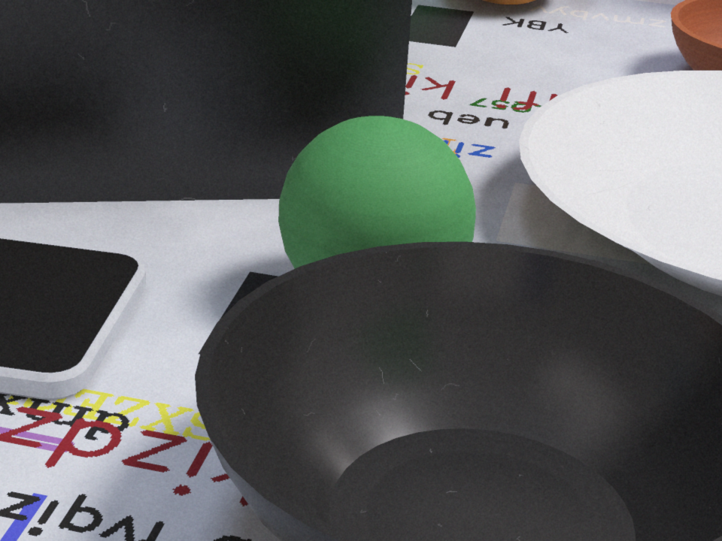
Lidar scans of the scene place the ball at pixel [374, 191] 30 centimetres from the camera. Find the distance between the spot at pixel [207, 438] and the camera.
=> Approx. 28.1 centimetres
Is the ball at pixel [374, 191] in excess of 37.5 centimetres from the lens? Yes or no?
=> No
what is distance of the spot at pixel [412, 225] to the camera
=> Approx. 30.1 centimetres
